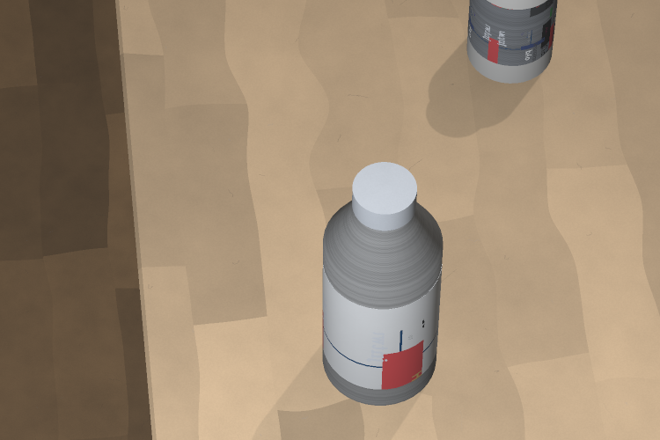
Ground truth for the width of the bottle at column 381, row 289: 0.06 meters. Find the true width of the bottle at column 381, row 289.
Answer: 0.06 meters
